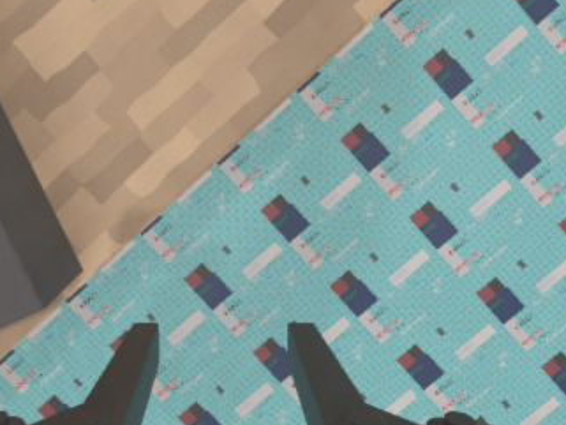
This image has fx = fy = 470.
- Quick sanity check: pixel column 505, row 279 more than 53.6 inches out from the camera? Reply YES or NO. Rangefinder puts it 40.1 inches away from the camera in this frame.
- NO
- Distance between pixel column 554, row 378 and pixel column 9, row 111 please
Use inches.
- It comes to 45.9 inches.
